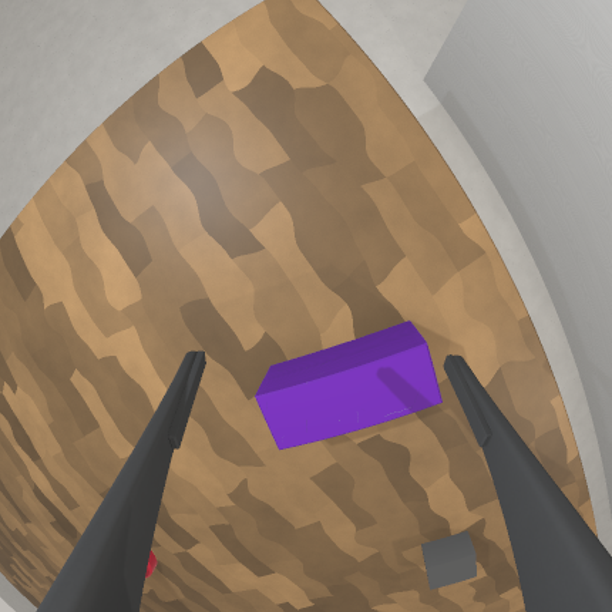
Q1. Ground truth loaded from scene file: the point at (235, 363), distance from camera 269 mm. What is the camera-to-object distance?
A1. 269 mm

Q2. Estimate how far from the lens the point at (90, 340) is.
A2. 279 mm

